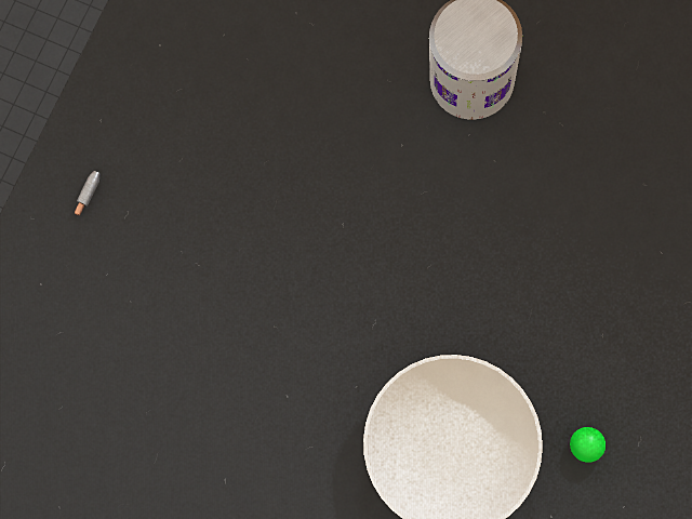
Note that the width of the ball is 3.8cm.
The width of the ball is 3.8cm.
